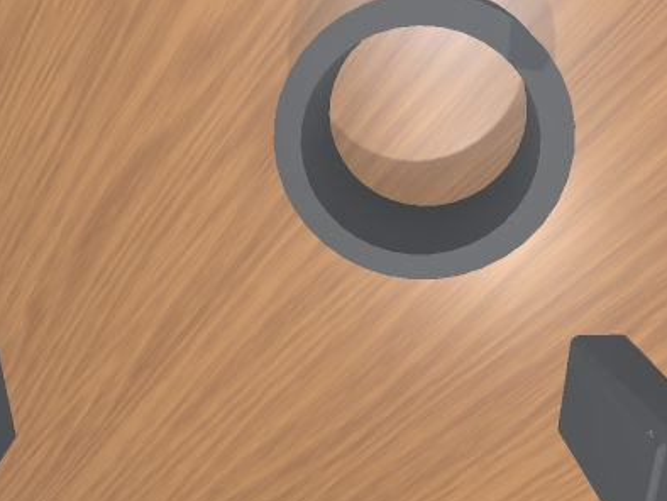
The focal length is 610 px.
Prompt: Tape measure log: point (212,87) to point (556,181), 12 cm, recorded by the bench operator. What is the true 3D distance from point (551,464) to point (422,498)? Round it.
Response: It comes to 6 cm.

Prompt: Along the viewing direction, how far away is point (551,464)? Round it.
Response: 25 cm from the camera.

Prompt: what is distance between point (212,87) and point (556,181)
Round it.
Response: 12 cm, going by the figure you gave.

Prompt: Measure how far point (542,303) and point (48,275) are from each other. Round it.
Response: I get 21 cm.

